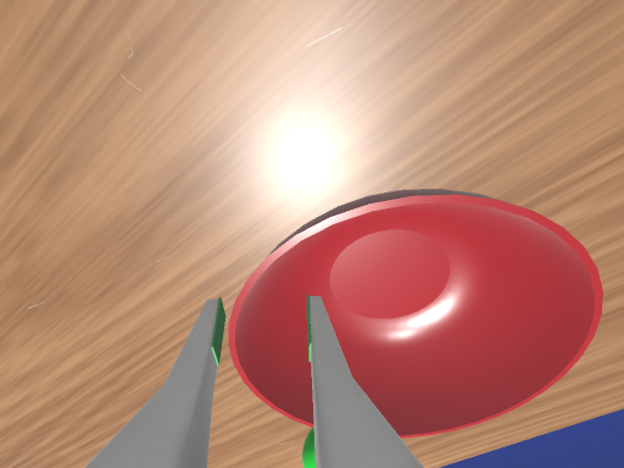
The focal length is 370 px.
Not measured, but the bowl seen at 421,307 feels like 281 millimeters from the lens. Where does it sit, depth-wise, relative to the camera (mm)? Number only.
214
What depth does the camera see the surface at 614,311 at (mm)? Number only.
222
